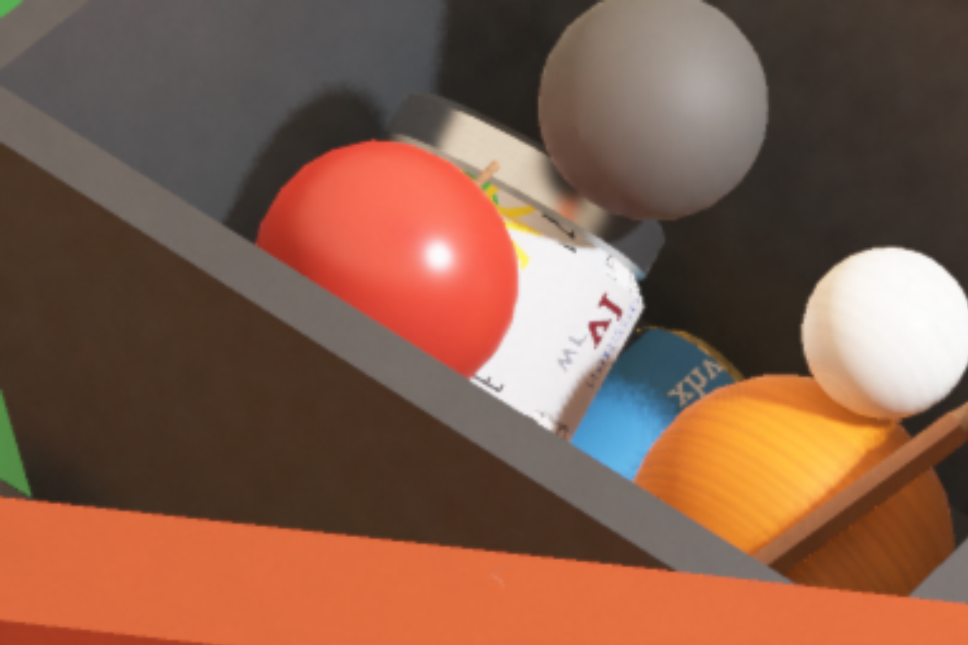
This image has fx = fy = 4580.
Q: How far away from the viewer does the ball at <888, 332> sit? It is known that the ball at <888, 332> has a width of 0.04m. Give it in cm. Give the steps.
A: Physical span ≈ 4.0 cm (from the question)
Opposite edges: (827, 393), (947, 273)
Span in pixels = √((947 − 827)² + (393 − 273)²) = 170 px
Distance = focal length × physical span / span in pixels = 4580 × 4.0 / 170 = 107.8 cm
